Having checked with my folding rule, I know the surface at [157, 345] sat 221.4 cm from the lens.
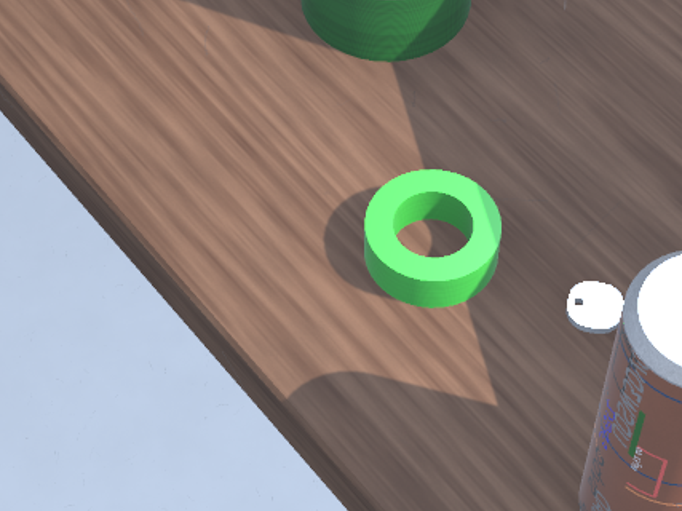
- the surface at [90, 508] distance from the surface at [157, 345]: 22 cm
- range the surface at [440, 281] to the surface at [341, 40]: 18.3 cm
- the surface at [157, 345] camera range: 221.4 cm
